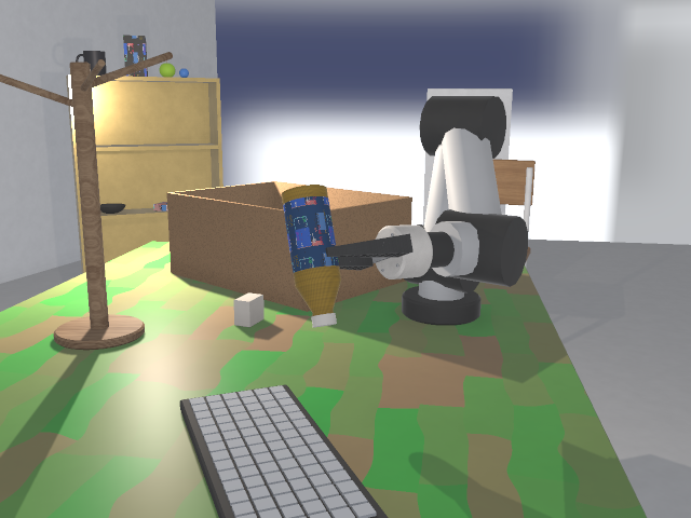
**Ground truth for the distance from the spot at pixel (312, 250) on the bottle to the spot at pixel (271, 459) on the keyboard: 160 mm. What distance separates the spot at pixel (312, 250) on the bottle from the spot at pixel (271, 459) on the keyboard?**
160 mm

